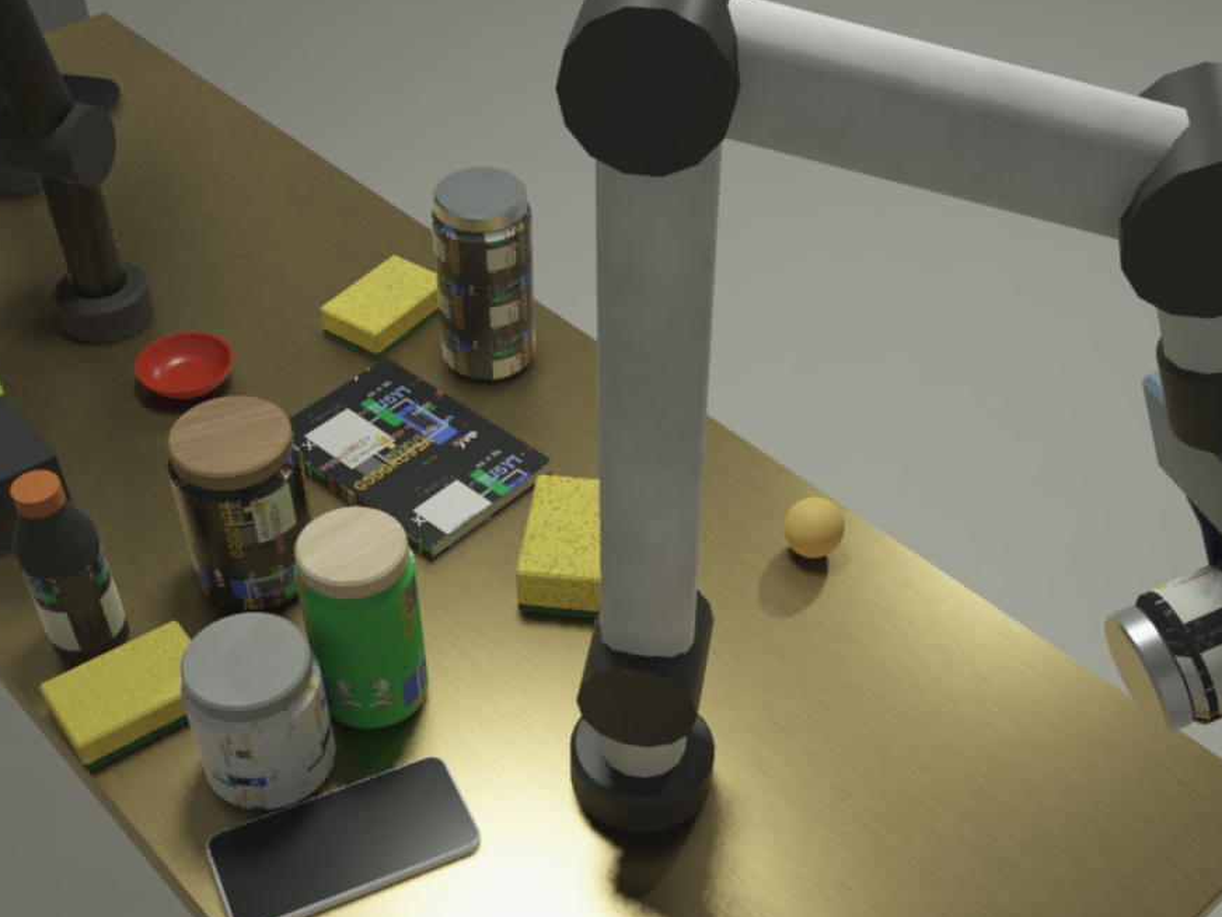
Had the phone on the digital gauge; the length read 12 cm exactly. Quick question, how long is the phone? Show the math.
Physical span ≈ 12.0 cm (given)
So the length is 12.0 cm.
